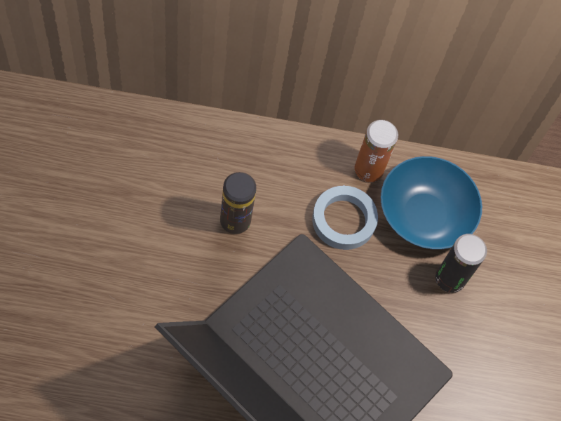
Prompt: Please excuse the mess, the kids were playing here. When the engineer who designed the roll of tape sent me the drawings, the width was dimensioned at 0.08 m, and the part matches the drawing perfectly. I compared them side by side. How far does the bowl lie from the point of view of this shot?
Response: 1.27 m from the camera.

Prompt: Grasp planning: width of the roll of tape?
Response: 0.08 m wide.

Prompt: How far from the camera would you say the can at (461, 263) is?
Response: The depth is 1.14 m.

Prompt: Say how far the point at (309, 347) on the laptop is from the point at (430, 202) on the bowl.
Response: It comes to 0.26 m.

